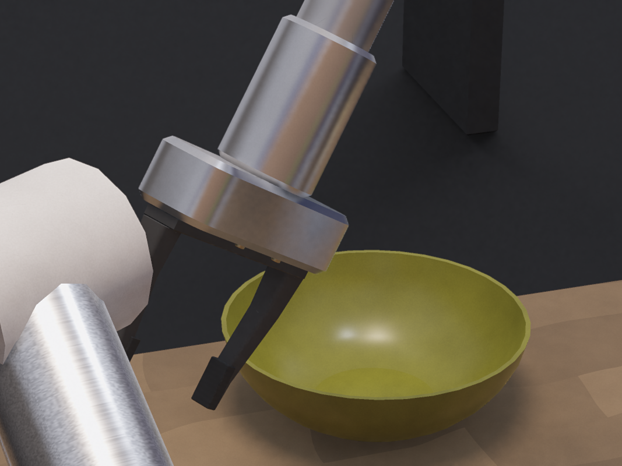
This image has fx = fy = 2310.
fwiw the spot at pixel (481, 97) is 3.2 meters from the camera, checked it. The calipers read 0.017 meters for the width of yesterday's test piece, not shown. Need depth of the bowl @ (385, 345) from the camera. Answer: Roughly 1.295 meters.
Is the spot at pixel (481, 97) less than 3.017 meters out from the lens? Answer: No.
